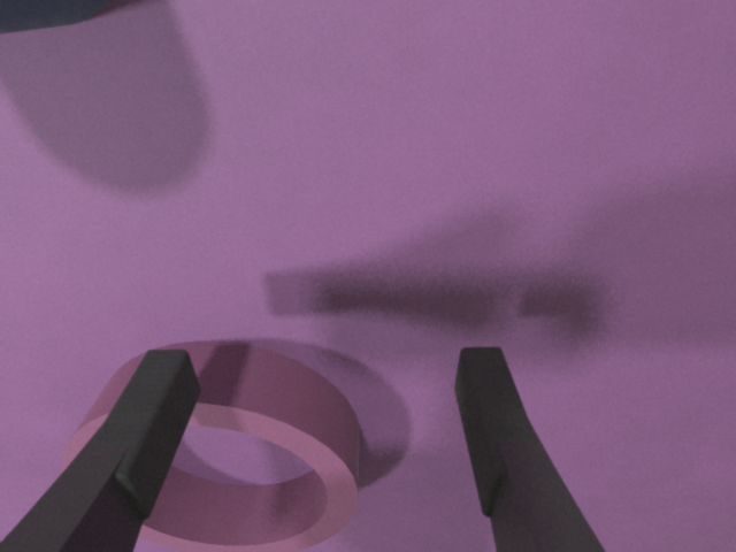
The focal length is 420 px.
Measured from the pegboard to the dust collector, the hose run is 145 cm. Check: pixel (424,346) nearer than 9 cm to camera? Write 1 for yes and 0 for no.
0

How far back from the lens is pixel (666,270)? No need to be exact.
Estimated at 12 cm.

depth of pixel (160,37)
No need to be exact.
The camera is 9 cm from pixel (160,37).

